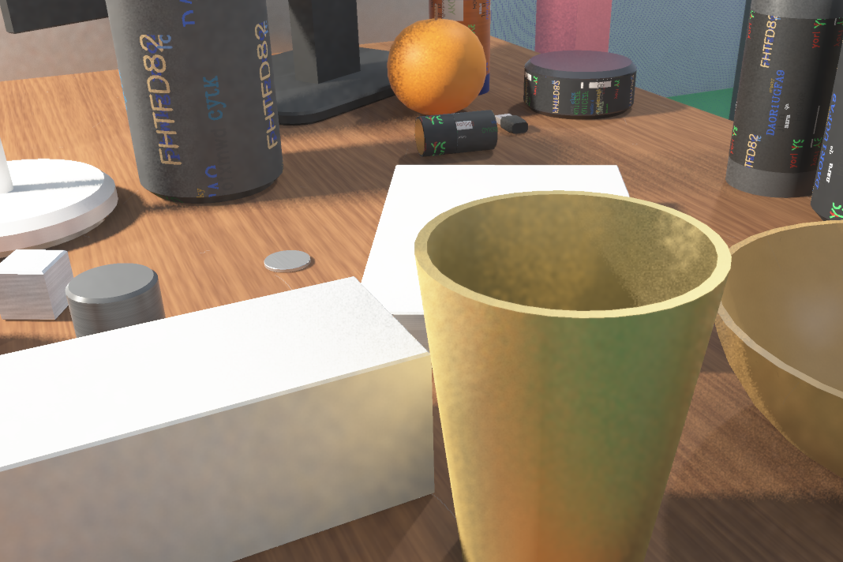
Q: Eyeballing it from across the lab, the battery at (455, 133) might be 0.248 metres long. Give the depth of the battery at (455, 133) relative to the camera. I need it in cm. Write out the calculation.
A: Physical size ~ 5.4 cm
Opposite edges: (415, 137), (496, 129)
Size in the image = sqrt((496 - 415)**2 + (137 - 129)**2) = 81 px
Focal length ~ 870 px
Depth = focal length * physical size / size in the image = 870 * 5.4 / 81 = 58.0 cm
